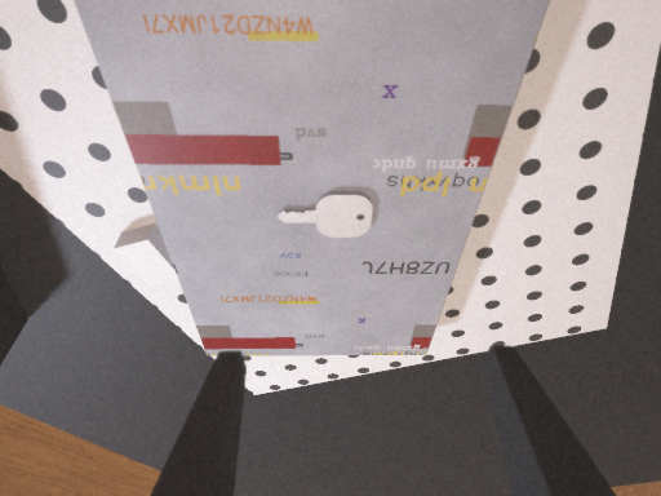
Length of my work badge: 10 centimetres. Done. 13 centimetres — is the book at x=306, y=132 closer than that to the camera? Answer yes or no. no
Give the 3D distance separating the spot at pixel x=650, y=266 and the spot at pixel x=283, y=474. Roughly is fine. 49 centimetres
